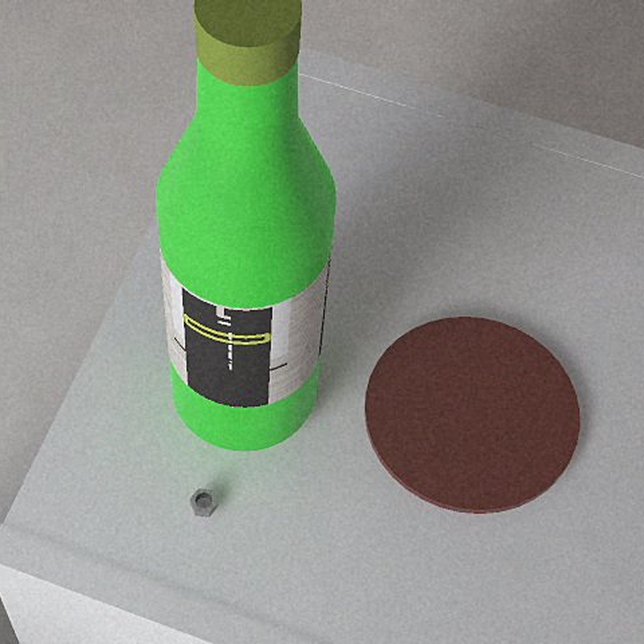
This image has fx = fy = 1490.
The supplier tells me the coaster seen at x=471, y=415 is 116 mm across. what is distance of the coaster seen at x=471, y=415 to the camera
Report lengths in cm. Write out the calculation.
Real size: about 11.6 cm (as stated)
Opposite edges: (365, 415), (578, 415)
Size in pixels = 578 - 365 = 213 px
Depth = focal length * real size / size in pixels = 1490 * 11.6 / 213 = 81.1 cm
